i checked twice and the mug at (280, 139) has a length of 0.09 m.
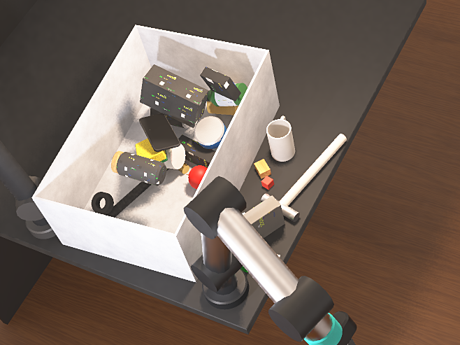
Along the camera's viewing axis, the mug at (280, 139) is 1.79 m out.
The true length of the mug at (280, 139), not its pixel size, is 0.09 m.
